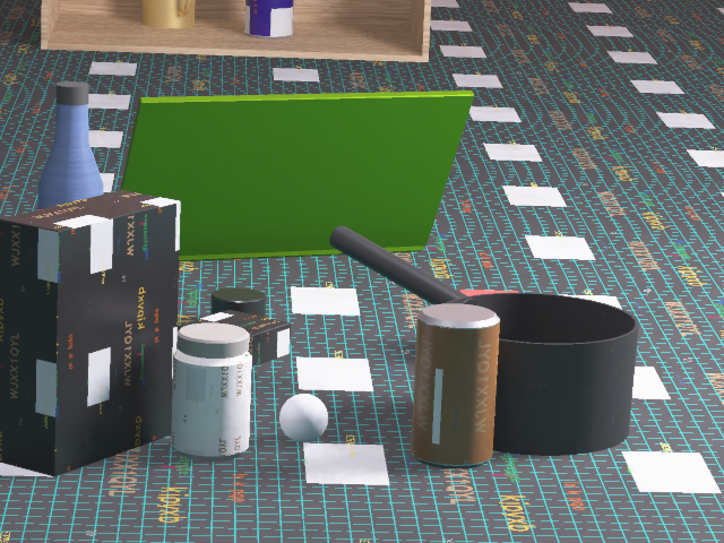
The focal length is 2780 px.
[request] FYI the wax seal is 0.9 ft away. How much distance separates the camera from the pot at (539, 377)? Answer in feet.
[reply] 7.4 ft
